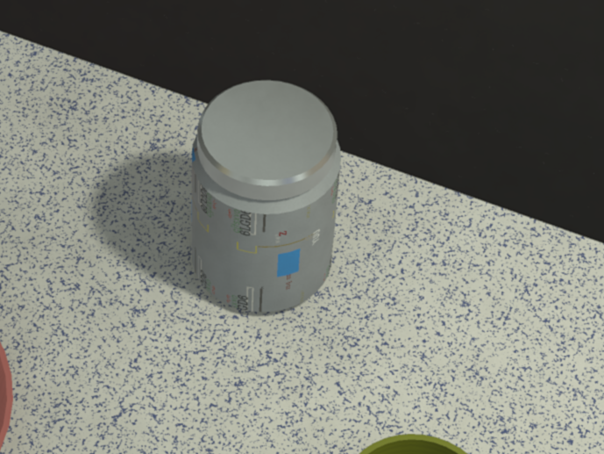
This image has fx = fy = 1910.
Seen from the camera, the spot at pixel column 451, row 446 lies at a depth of 858 mm.
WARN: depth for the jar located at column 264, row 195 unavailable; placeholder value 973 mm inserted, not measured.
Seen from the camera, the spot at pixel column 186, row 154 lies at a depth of 1073 mm.
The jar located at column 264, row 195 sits 930 mm from the camera.
